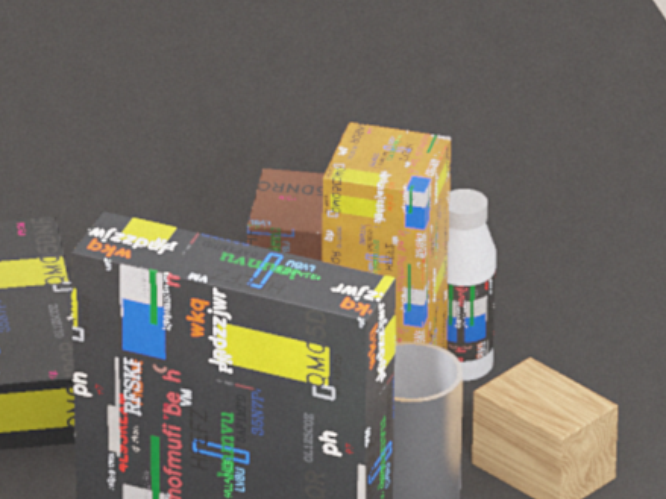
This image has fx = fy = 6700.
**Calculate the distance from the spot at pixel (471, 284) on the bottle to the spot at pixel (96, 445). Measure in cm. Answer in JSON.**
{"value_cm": 36}

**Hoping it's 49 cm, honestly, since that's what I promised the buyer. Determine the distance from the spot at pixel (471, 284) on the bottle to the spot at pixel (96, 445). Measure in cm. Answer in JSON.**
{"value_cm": 36}

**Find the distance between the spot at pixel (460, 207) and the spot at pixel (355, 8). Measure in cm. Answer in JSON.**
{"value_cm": 48}

